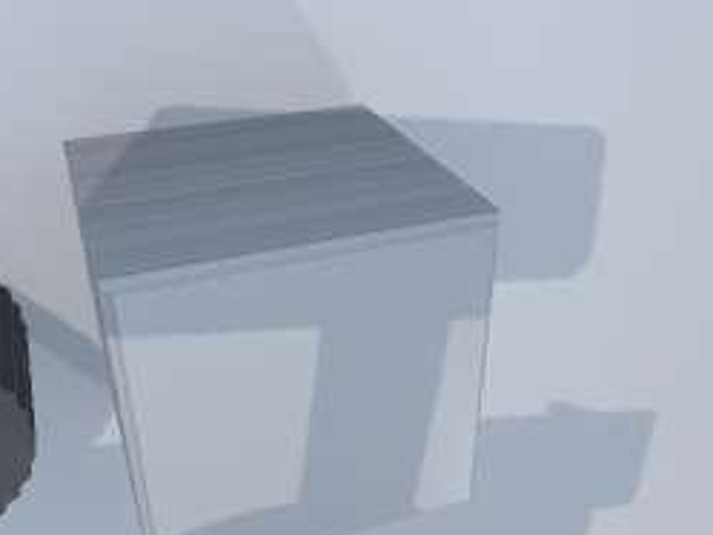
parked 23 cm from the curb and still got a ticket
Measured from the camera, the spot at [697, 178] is 16.1 cm away.
